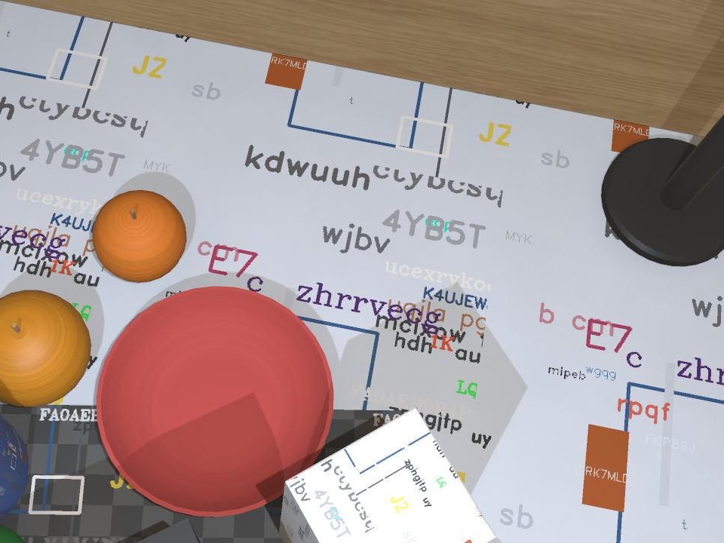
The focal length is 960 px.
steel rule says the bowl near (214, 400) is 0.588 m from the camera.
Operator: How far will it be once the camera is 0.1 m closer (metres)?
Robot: That comes to 0.488 m.
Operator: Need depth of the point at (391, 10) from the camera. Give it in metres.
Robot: That's 1.467 m.
